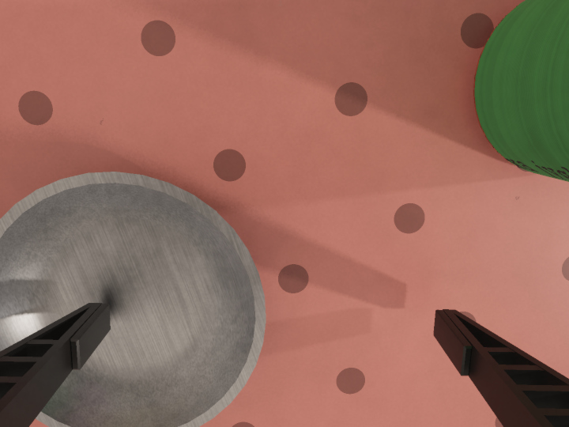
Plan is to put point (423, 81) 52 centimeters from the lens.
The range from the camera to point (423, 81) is 14.7 centimeters.
